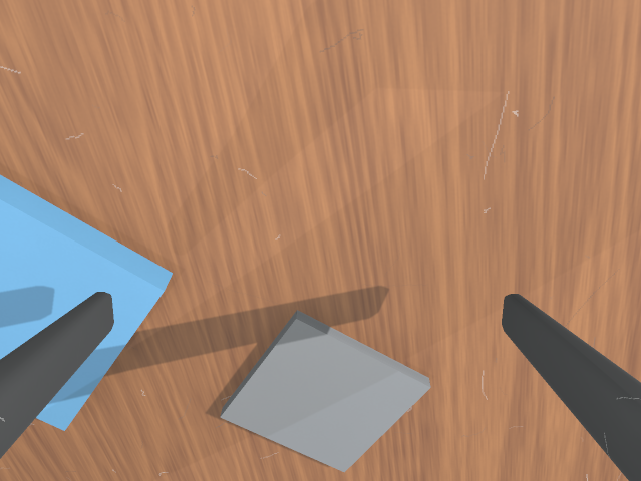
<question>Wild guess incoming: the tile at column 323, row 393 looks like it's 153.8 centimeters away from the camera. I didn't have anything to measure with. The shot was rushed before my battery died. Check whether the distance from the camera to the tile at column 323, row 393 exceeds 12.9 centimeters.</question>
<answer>yes</answer>
